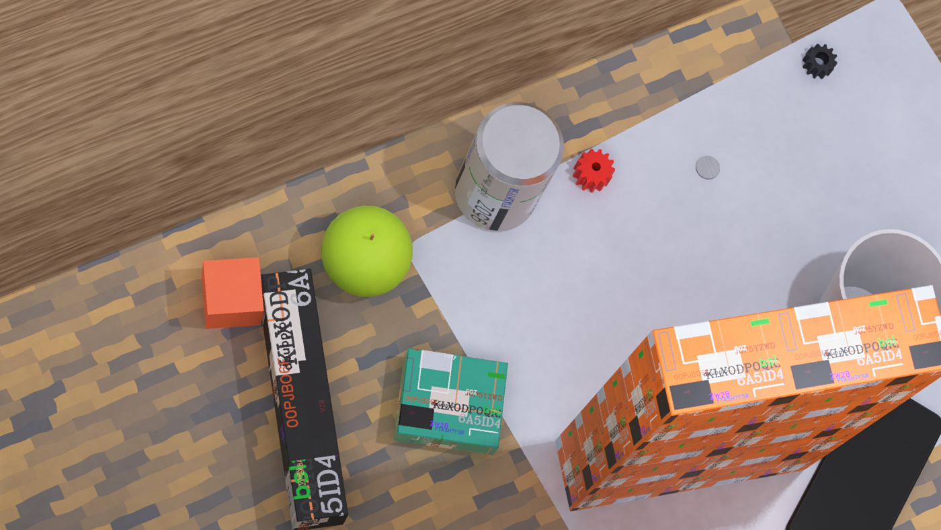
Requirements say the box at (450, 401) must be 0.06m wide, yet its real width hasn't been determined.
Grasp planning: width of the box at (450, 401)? approximately 0.08m
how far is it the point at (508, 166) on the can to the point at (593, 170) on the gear approximately 0.14m
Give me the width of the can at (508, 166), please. approximately 0.06m
